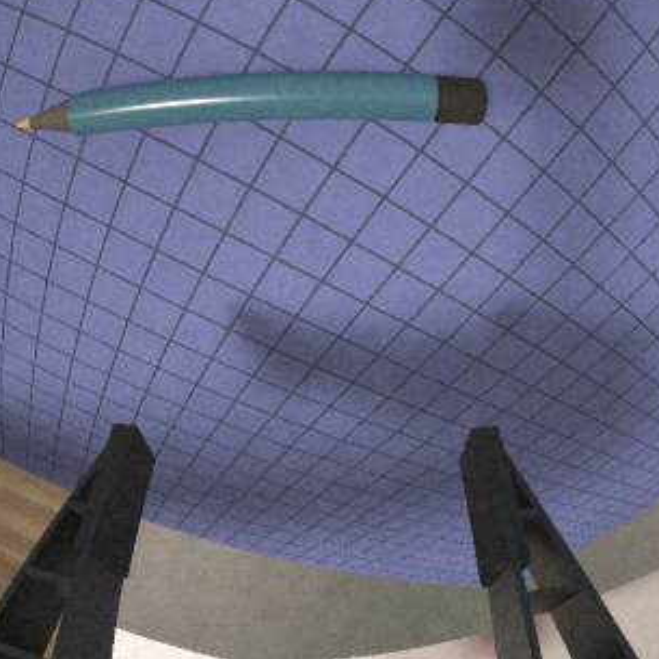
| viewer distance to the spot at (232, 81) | 9.8cm |
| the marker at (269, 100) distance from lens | 9.9cm |
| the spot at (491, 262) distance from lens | 14.4cm |
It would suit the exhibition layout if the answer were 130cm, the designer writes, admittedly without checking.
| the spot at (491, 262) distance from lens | 14.4cm |
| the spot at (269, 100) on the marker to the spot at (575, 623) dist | 13.6cm |
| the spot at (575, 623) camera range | 7.3cm |
